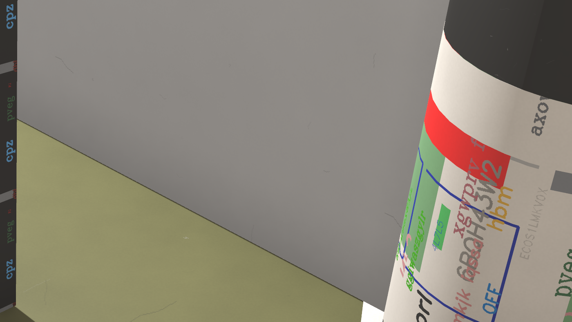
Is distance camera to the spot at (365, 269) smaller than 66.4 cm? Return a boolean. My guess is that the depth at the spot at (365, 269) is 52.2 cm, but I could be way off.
True
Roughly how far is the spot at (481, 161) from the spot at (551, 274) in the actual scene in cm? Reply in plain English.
From the spot at (481, 161) to the spot at (551, 274) it is 4.1 cm.
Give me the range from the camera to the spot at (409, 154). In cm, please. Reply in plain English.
The spot at (409, 154) sits 43.5 cm from the camera.
